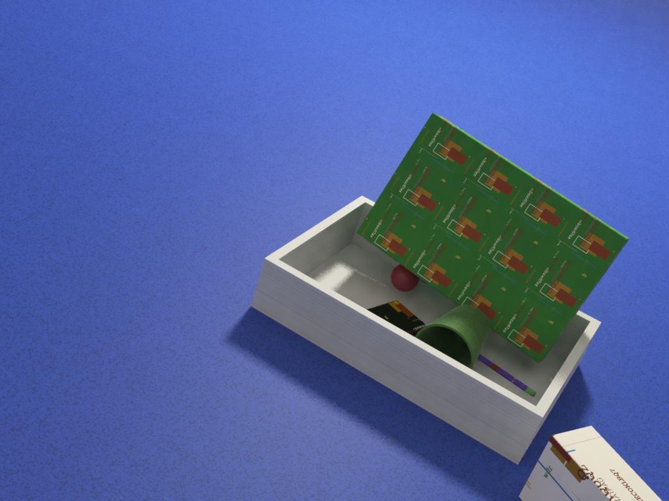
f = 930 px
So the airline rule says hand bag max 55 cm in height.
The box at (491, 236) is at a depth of 121 cm.
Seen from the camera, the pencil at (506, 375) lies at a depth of 119 cm.
